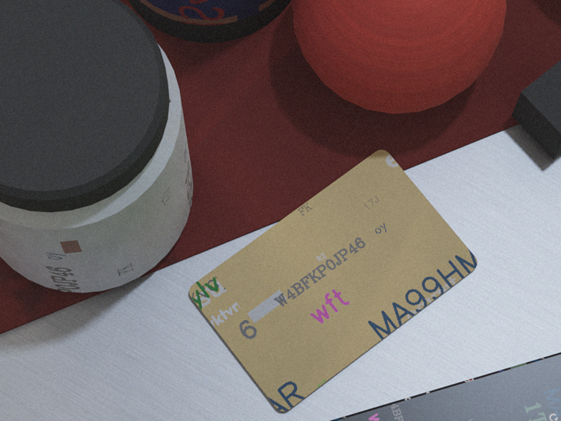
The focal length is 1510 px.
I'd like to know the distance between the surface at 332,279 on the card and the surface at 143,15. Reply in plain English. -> Around 11.8 cm.
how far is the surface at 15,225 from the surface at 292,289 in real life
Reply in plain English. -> ~11.1 cm
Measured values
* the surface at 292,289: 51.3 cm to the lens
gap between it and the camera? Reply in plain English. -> The stated value is 51.3 cm.
